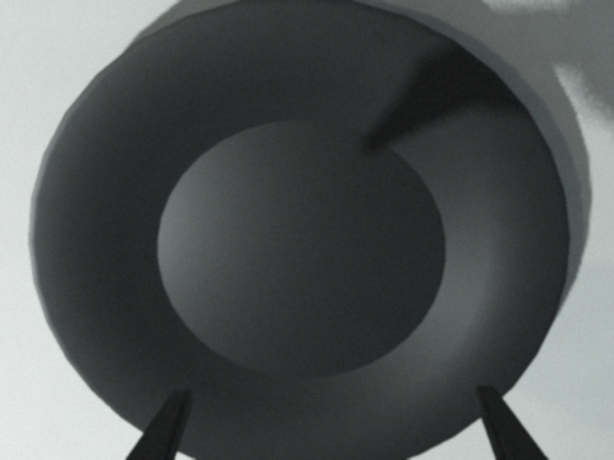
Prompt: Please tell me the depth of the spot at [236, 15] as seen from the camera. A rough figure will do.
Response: around 0.22 meters

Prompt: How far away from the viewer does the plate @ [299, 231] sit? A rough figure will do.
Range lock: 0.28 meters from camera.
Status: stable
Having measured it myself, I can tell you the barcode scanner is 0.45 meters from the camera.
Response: 0.28 meters

